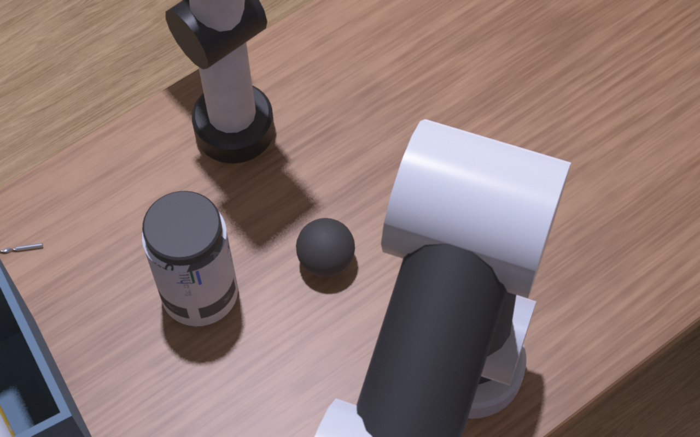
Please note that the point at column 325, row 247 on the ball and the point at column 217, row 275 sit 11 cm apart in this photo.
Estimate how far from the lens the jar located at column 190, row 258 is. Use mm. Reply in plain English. 1049 mm from the camera.
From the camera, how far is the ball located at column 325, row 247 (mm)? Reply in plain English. 1148 mm from the camera.
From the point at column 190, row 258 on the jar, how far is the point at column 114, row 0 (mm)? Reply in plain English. It comes to 1283 mm.
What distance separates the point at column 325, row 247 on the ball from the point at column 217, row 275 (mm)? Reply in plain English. 110 mm
